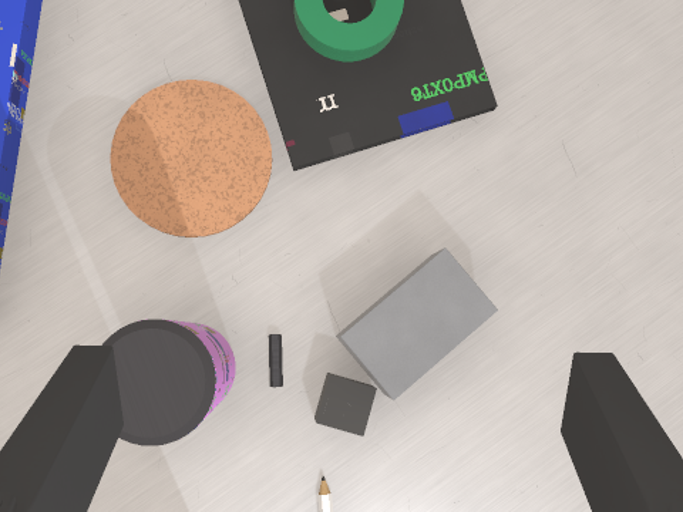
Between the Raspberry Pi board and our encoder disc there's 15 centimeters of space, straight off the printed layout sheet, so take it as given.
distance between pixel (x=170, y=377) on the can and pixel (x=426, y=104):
24 centimeters
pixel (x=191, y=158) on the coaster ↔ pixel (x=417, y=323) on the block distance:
17 centimeters
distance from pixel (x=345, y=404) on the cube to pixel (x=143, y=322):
15 centimeters
